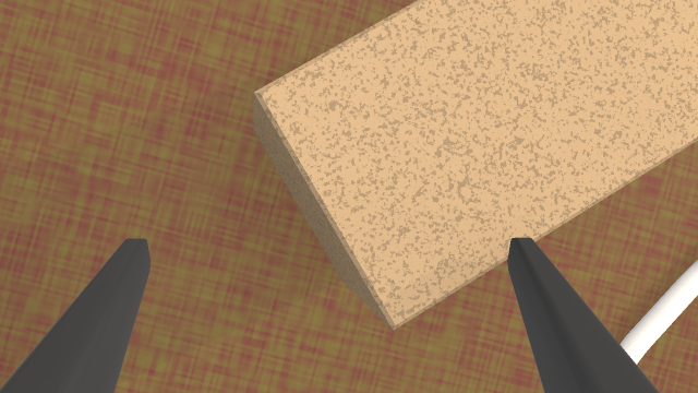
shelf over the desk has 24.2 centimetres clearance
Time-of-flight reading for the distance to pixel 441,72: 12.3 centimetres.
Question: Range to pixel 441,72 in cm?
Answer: 12.3

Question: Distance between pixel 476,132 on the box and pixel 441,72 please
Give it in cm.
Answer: 1.2

